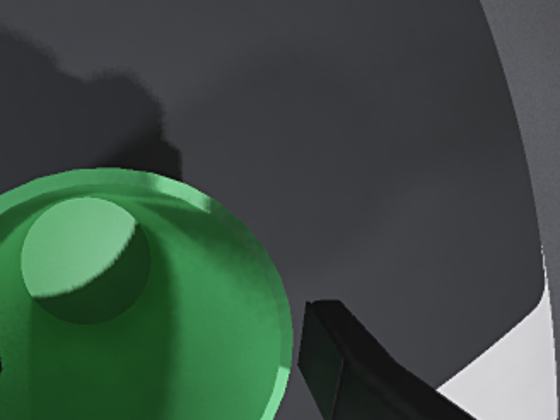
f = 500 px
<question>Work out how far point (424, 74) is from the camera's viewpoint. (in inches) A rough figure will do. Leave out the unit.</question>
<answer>10</answer>
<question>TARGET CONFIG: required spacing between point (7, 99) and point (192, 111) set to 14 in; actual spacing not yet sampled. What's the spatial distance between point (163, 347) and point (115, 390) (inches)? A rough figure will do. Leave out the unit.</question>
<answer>1</answer>
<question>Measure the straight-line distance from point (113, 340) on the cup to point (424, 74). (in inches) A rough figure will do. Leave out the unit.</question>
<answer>8</answer>
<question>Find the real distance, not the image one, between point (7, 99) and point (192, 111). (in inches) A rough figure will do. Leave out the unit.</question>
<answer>3</answer>
